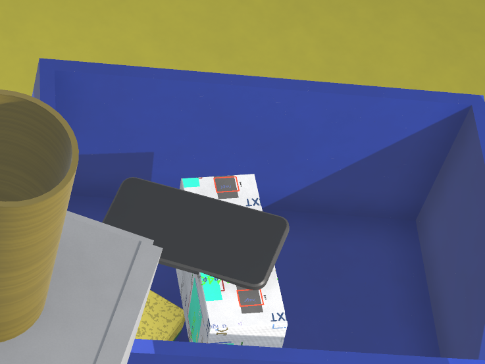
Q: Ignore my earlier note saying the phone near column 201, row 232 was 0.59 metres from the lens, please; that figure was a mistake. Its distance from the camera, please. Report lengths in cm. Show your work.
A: Real size ≈ 15.1 cm
Endpoints: (109, 208), (277, 256)
Size in the image = √((277 - 109)² + (256 - 208)²) = 175 px
Focal length ≈ 1770 px
Distance = focal length × real size / size in the image = 1770 × 15.1 / 175 = 152.7 cm
